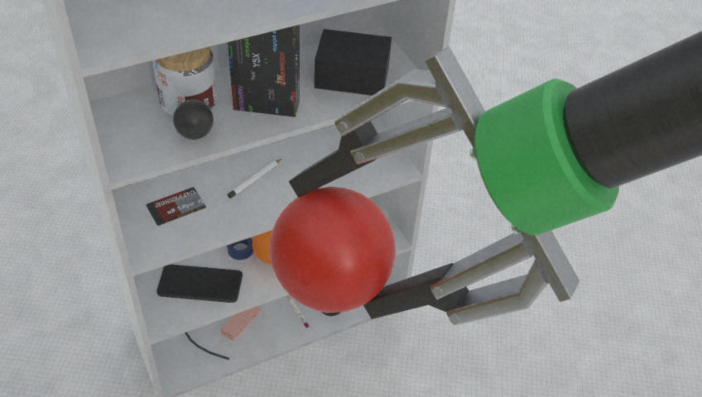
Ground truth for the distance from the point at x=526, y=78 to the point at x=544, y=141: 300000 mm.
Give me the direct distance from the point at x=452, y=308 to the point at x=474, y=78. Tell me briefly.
They're about 1931 mm apart.

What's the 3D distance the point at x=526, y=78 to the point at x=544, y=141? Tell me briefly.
That 300000 mm doesn't fit this picture. I'd estimate 2021 mm.

